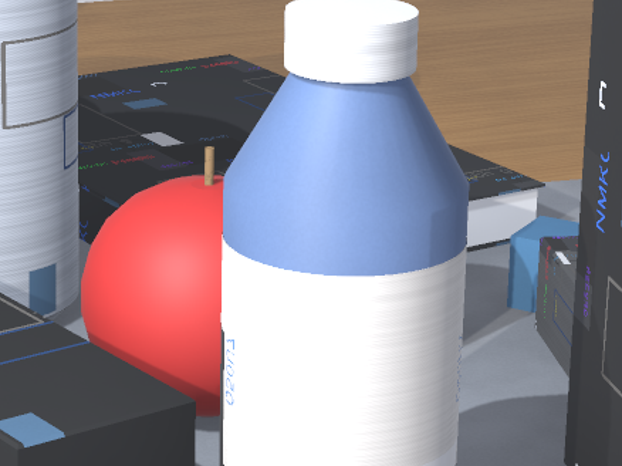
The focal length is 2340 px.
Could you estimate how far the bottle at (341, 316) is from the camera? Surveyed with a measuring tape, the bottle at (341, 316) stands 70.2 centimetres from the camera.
70.2 centimetres.
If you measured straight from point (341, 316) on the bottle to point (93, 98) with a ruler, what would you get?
About 49.9 centimetres.
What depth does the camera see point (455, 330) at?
About 72.7 centimetres.
